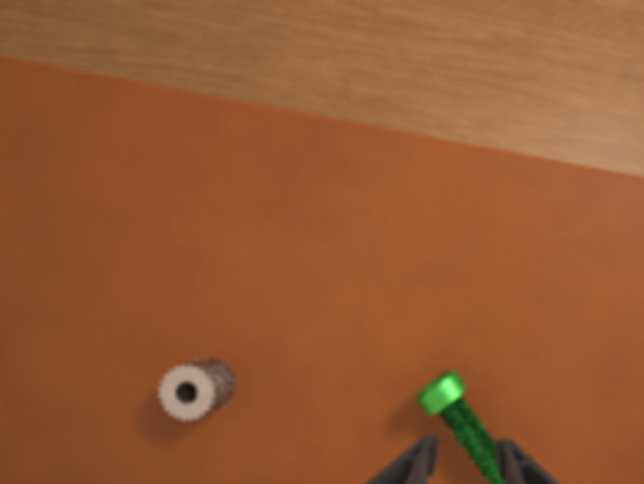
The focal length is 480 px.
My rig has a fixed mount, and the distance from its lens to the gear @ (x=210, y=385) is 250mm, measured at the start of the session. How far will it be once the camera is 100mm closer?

150mm.

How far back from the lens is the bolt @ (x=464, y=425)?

Roughly 214mm.

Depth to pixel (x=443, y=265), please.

Roughly 242mm.

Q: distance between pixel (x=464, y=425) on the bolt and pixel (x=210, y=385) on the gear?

Roughly 125mm.

